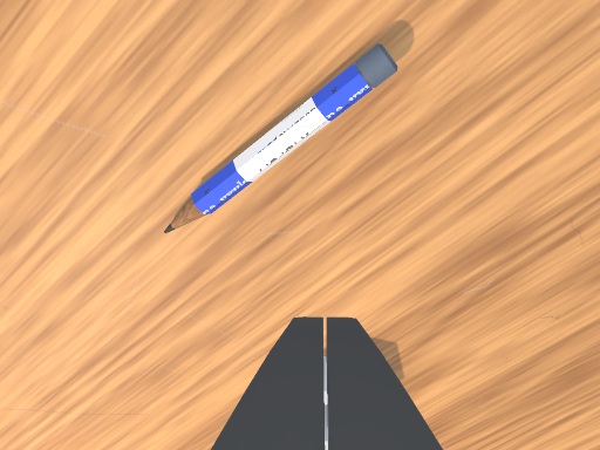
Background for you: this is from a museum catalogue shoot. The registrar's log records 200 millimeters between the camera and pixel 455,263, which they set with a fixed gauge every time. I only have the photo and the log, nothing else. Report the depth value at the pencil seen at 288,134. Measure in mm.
The depth is 164 millimeters.
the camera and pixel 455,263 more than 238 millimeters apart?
nope
